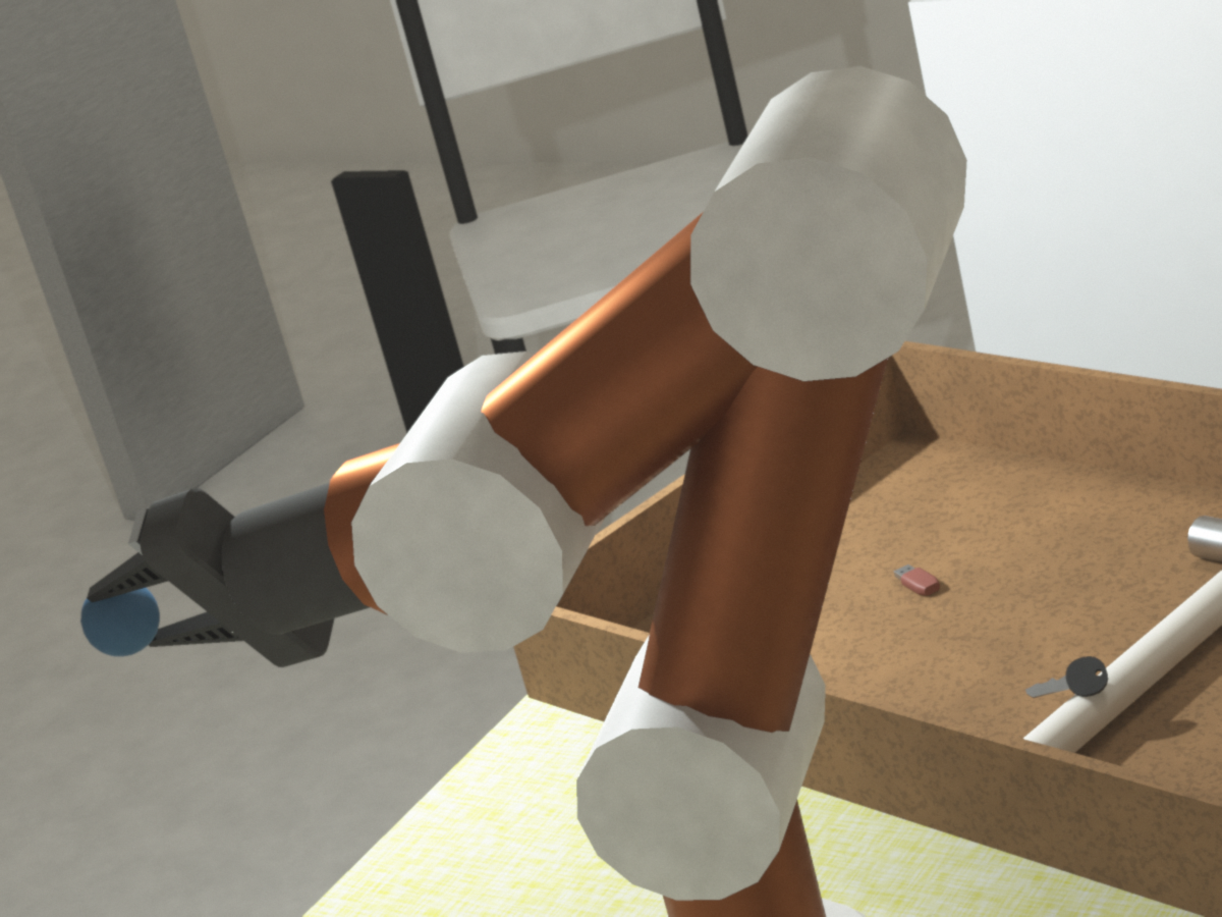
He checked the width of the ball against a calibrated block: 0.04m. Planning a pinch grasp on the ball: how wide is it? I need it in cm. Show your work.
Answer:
Real span ≈ 4.0 cm (given)
No estimate is needed, so the answer is 4.0 cm.
